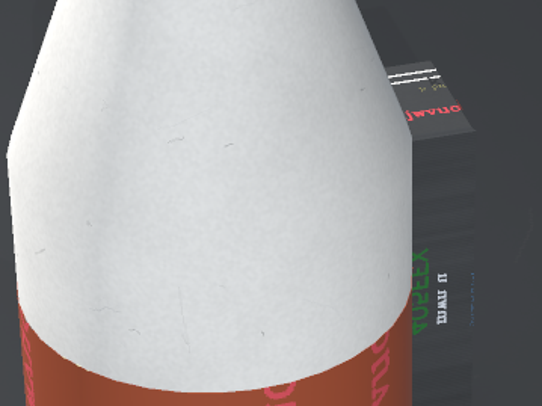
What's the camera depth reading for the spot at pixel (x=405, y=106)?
roughly 58.1 centimetres

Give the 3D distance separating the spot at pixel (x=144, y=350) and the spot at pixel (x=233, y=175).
roughly 3.1 centimetres

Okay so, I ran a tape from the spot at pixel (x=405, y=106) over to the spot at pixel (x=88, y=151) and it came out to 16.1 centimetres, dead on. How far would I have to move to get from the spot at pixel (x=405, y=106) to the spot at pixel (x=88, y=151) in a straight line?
16.1 centimetres

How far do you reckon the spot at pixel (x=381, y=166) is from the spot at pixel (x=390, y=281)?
roughly 1.9 centimetres

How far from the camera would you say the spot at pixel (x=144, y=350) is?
roughly 42.5 centimetres

